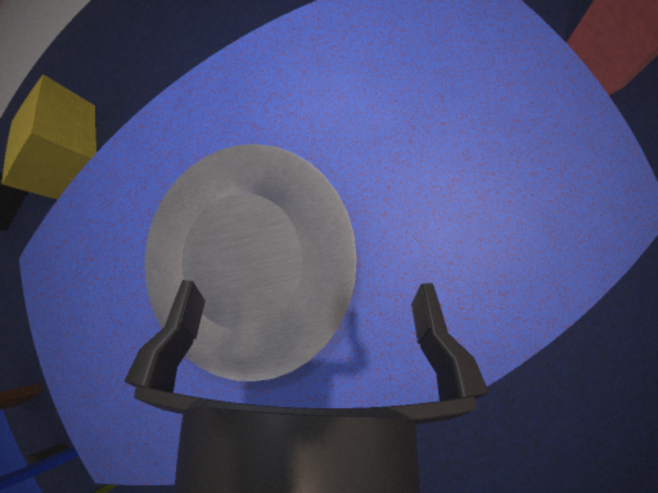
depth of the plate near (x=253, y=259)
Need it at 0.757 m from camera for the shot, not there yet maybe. 0.299 m
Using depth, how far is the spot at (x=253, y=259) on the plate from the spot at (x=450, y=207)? 0.212 m
